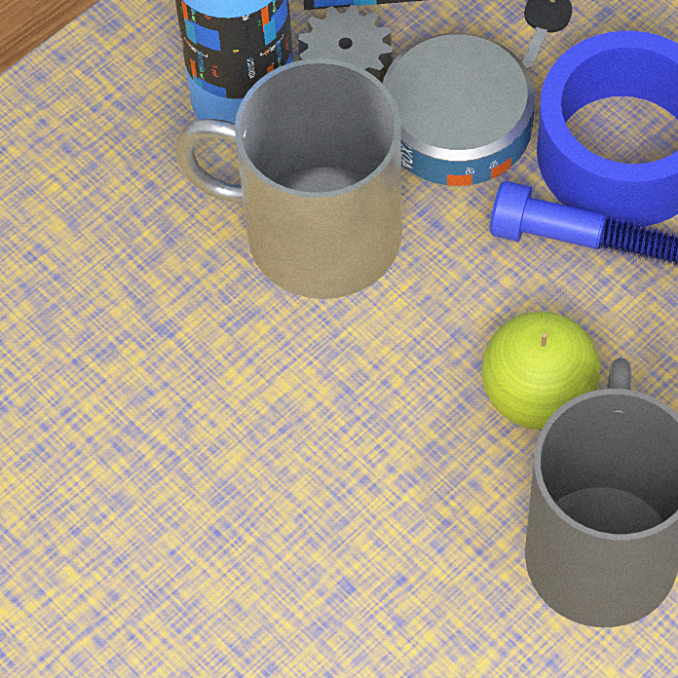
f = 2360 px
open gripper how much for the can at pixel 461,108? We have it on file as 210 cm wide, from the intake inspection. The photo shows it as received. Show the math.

210 cm can't be right, so I'll go by the picture.
Depth ≈ 129.5 cm
Endpoints: (400, 122), (533, 92)
Size in pixels = √((533 - 400)² + (122 - 92)²) = 136 px
Actual size = depth · size in pixels / focal length = 129.5 · 136 / 2360 = 7.5 cm
